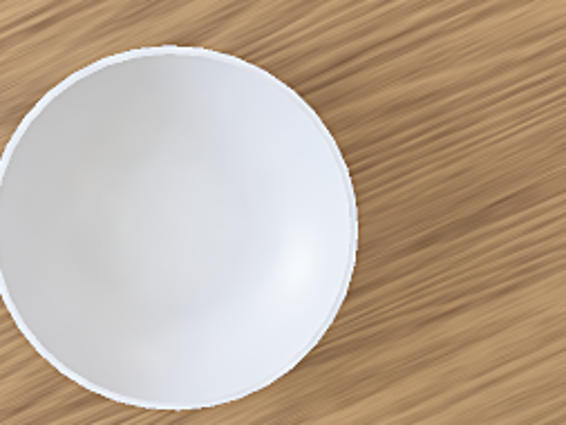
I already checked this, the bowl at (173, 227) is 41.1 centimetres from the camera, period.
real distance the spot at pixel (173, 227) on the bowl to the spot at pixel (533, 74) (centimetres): 17.1
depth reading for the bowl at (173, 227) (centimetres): 41.1
